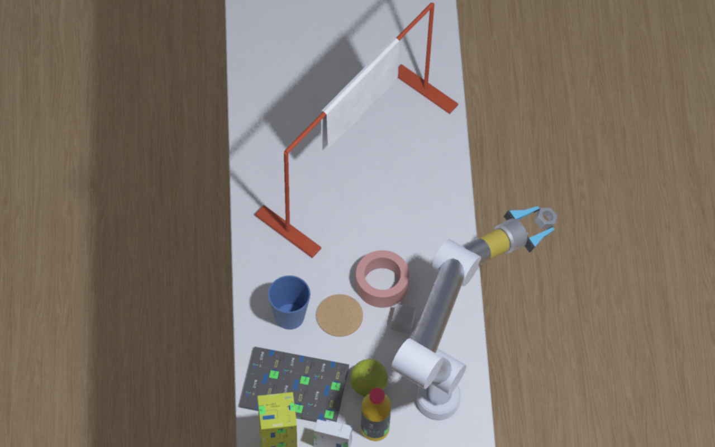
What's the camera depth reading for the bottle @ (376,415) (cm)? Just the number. 433
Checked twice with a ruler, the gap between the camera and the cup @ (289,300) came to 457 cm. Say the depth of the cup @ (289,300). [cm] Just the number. 457
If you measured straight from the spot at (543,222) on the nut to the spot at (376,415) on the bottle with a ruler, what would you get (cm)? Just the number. 53
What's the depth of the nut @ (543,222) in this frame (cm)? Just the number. 448
